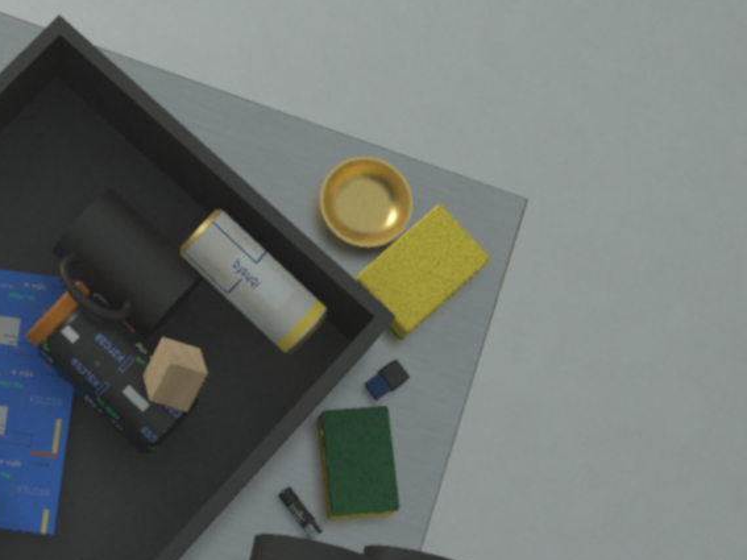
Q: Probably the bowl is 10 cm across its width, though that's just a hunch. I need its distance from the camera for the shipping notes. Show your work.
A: Real size ~ 8.5 cm
Endpoints: (320, 201), (411, 201)
Size in the image = 411 - 320 = 91 px
Focal length ~ 2140 px
Distance from the camera = focal length * real size / size in the image = 2140 * 8.5 / 91 = 199.9 cm
